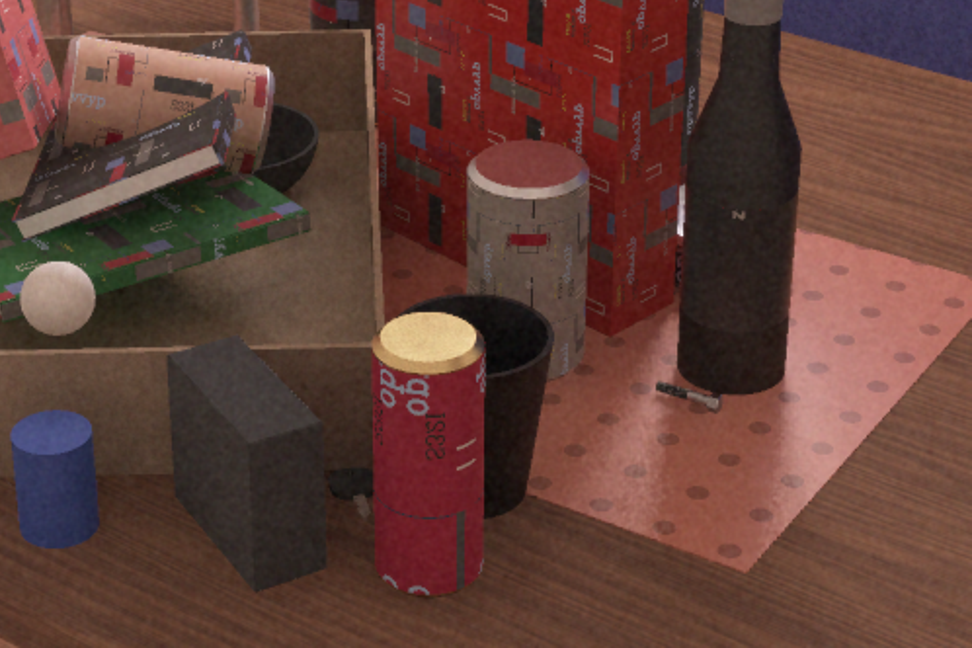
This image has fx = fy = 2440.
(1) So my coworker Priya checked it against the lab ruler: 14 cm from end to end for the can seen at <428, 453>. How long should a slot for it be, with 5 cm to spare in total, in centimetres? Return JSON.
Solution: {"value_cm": 19}
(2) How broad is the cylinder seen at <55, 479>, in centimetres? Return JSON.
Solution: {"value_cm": 3.9}
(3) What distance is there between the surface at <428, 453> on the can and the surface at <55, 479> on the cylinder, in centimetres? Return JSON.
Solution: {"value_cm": 19.6}
